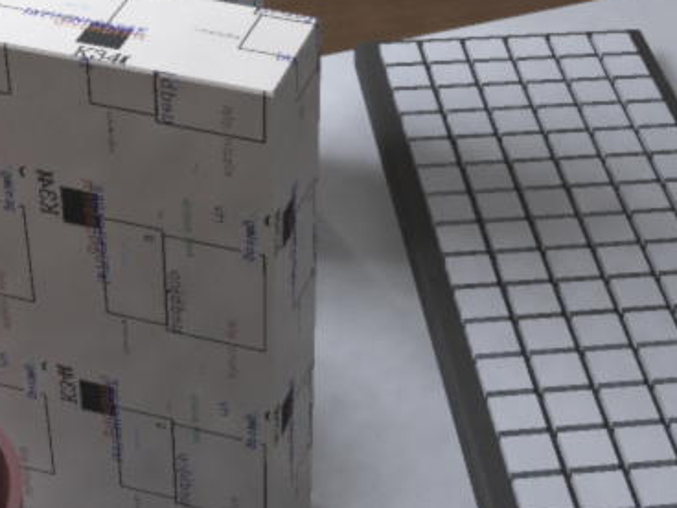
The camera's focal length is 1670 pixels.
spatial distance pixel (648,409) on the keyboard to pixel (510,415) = 4.6 cm.
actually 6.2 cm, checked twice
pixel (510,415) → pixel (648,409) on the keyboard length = 6.2 cm.
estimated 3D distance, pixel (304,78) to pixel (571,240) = 30.3 cm.
